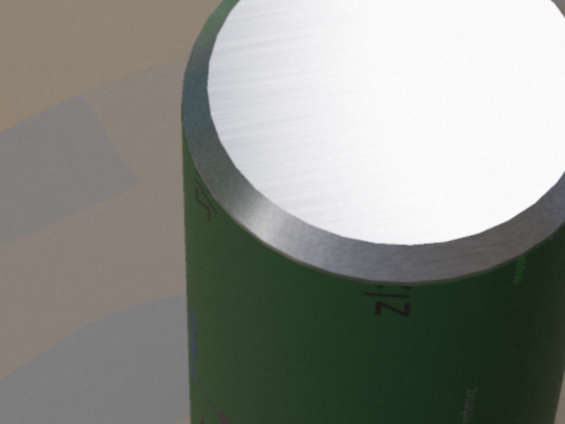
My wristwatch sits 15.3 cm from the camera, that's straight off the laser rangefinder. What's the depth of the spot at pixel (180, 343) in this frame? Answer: 52.4 cm
